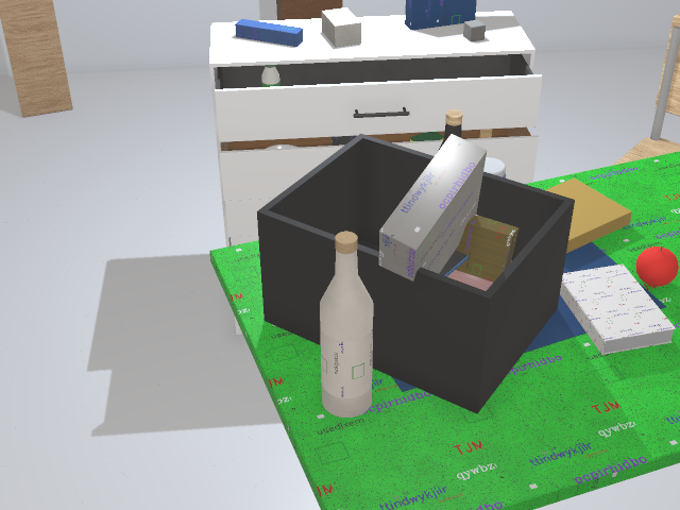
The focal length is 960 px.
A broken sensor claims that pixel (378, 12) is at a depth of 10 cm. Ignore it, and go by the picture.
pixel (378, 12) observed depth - 438 cm.
